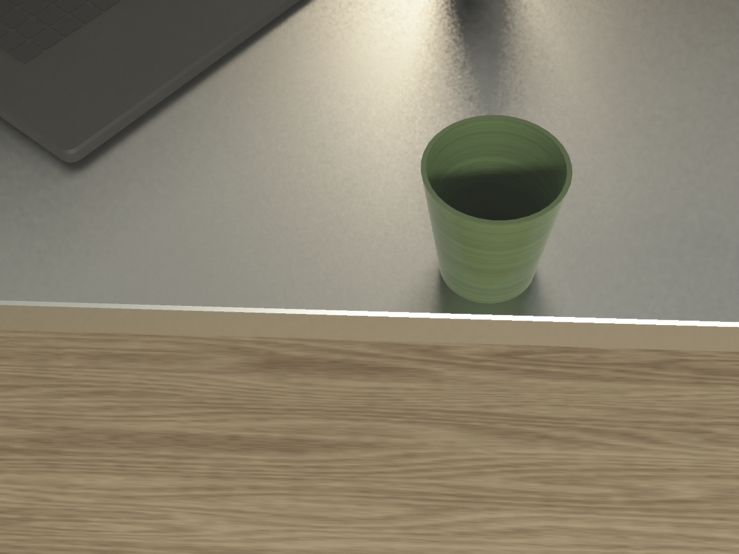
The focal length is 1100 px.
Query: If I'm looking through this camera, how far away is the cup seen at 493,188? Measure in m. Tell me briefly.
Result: That's 0.676 meters.
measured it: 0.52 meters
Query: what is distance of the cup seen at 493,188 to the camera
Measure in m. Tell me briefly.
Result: Using the given value, 0.52 meters.
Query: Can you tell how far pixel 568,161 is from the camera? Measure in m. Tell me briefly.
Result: 0.475 meters from the camera.
